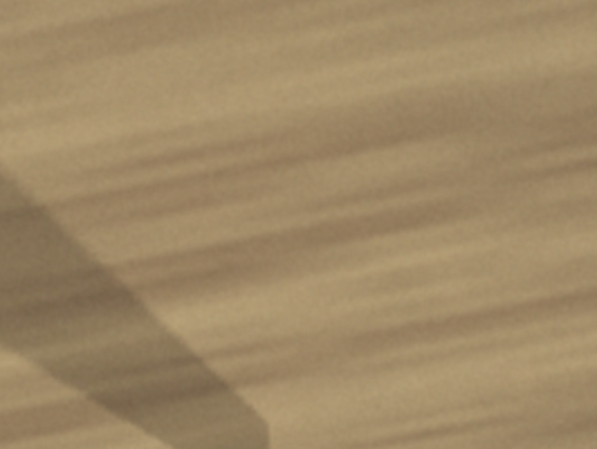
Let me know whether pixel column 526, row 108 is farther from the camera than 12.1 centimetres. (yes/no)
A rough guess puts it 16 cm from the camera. no
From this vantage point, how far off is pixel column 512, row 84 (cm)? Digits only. 10.3
